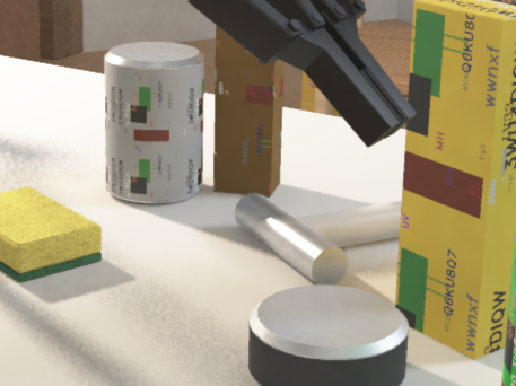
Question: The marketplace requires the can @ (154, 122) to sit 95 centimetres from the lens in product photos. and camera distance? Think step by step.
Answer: True span ≈ 7.2 cm
Opposite edges: (105, 123), (202, 123)
Apparent span = 202 - 105 = 97 px
Focal length ≈ 1210 px
Distance from the camera = focal length · true span / apparent span = 1210 · 7.2 / 97 = 89.8 cm
